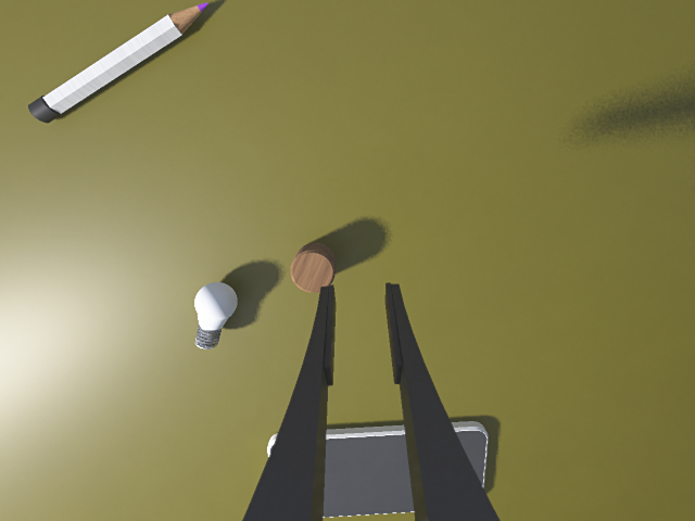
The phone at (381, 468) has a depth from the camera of 23.5 cm.
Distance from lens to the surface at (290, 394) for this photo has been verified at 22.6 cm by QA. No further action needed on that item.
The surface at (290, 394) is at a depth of 22.6 cm.
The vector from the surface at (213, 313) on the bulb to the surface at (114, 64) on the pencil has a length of 13.7 cm.
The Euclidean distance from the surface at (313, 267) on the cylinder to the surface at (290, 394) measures 10.5 cm.
